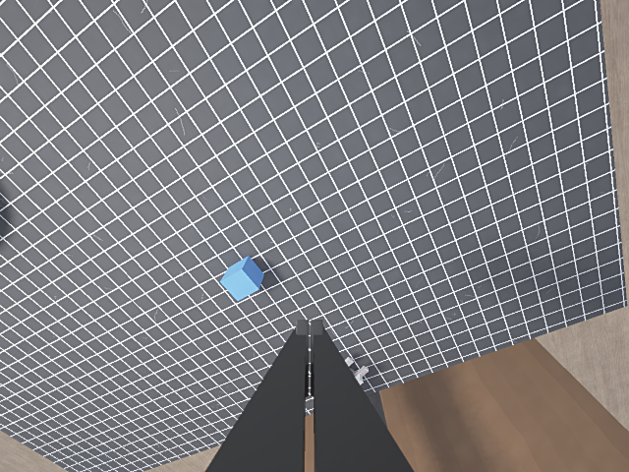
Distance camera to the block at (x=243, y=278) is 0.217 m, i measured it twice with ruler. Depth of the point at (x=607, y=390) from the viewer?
approximately 1.218 m
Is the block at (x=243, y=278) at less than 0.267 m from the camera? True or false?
true
